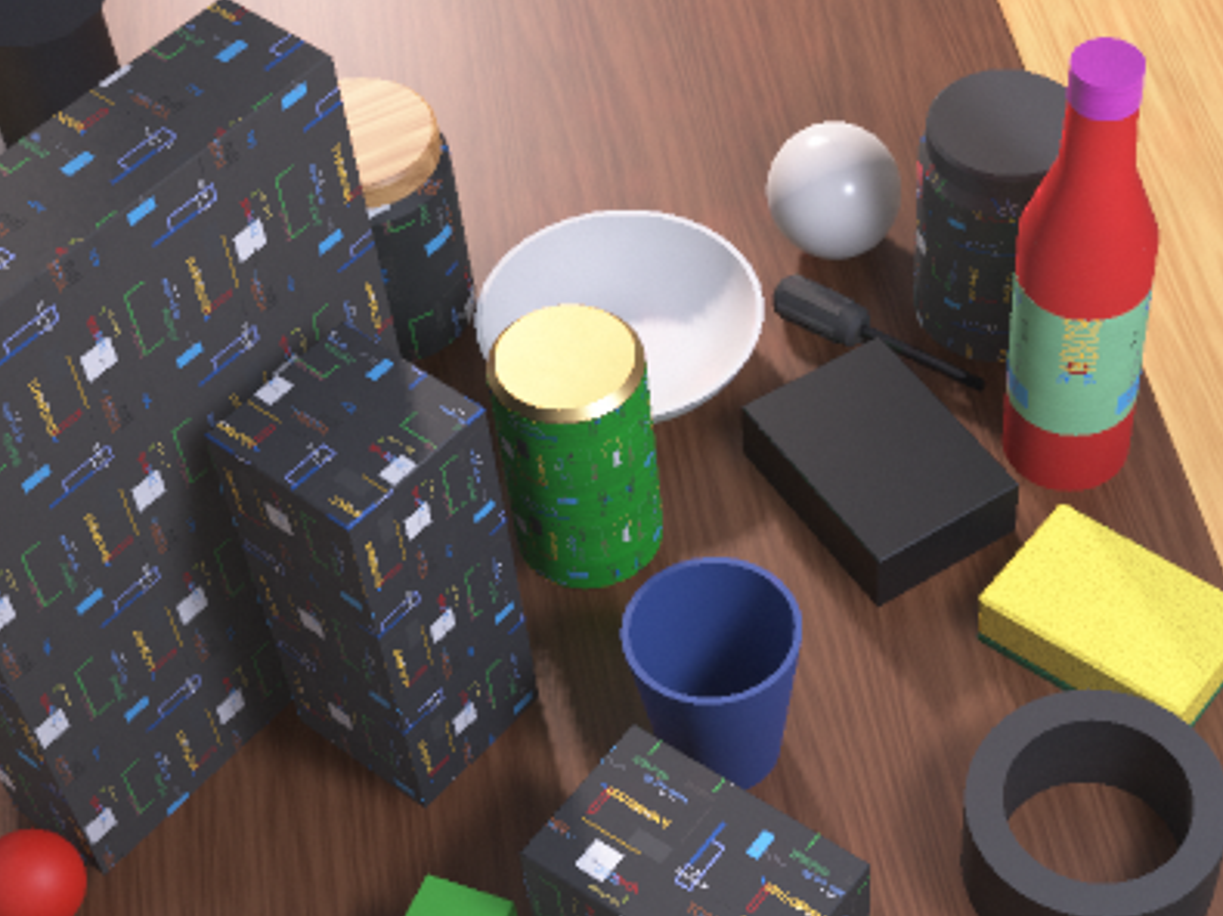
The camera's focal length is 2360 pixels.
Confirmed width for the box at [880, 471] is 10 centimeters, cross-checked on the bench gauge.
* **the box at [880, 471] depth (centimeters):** 92.2
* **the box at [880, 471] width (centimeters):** 10
